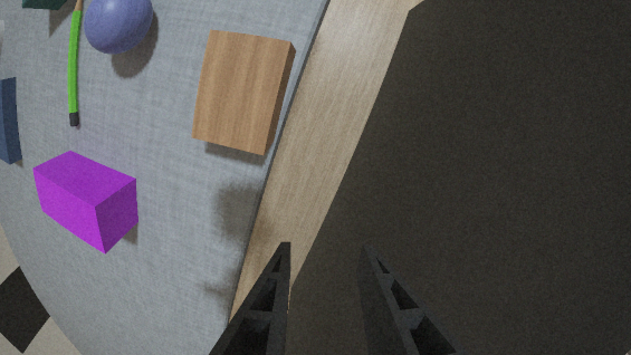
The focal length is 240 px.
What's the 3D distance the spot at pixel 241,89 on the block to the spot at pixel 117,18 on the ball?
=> ~74 millimeters.
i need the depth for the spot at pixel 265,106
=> ~90 millimeters.
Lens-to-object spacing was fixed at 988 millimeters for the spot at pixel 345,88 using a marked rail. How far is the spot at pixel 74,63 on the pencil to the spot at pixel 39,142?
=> ~111 millimeters.
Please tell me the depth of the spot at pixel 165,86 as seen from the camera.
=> ~109 millimeters.
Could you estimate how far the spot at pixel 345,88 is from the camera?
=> 988 millimeters.
